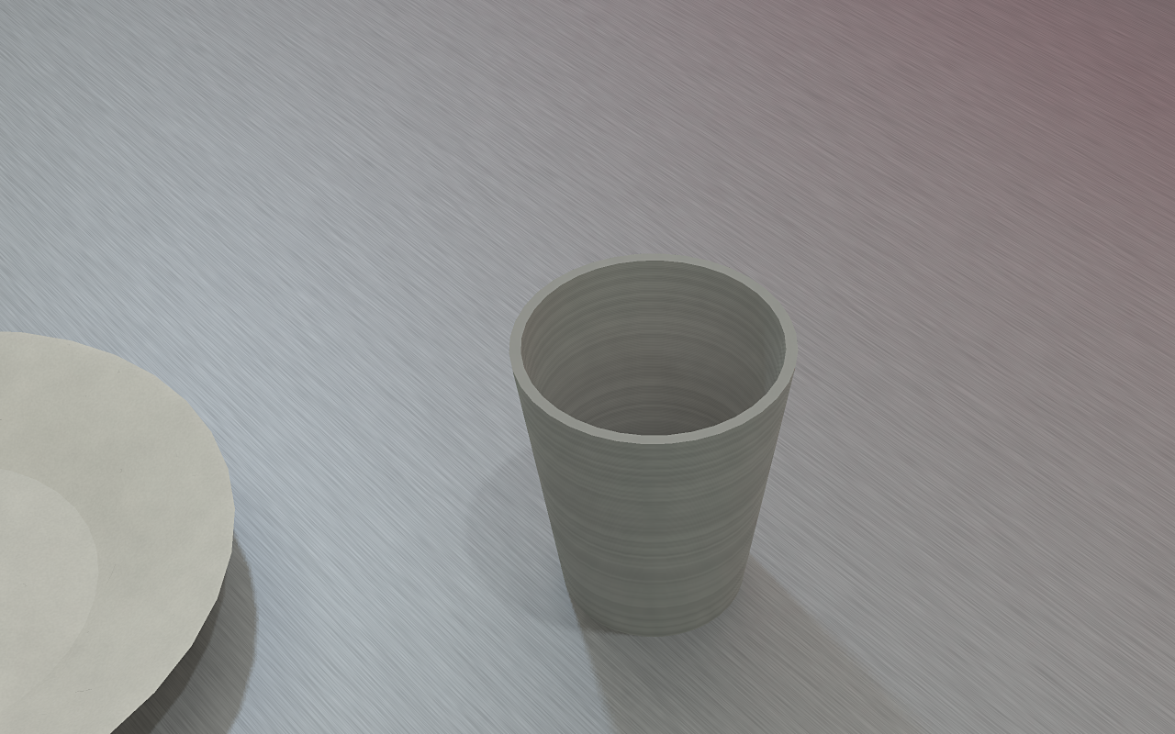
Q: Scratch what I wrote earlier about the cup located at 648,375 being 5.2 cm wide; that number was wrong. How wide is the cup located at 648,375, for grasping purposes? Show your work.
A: Distance from the camera: about 47.2 cm
Edge pixels: (538, 472), (784, 411)
Apparent size = sqrt((784 - 538)^2 + (472 - 411)^2) = 253 px
Focal length: about 1860 px
Real size = distance from the camera * apparent size / focal length = 47.2 * 253 / 1860 = 6.4 cm
